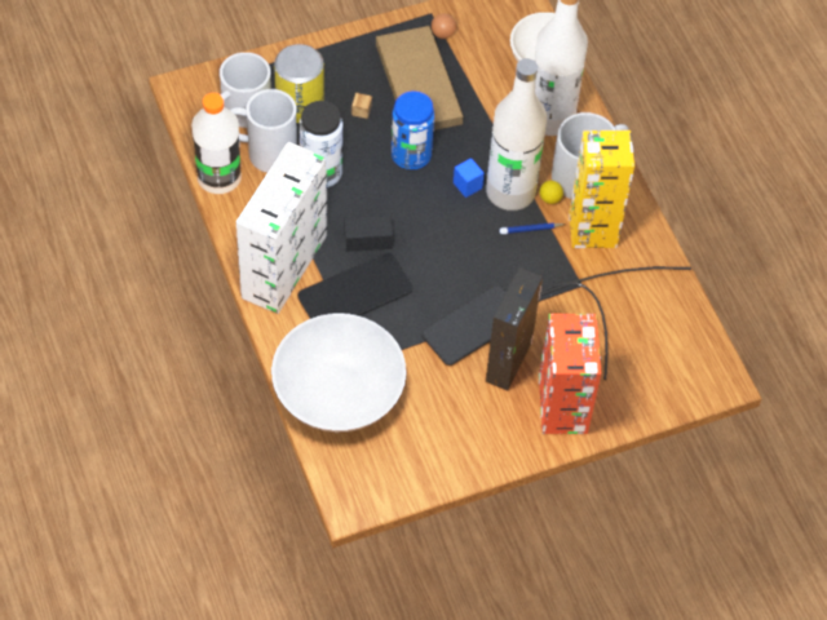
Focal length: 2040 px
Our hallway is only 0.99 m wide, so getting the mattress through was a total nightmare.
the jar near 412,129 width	0.06 m.
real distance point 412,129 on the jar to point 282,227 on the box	0.32 m.
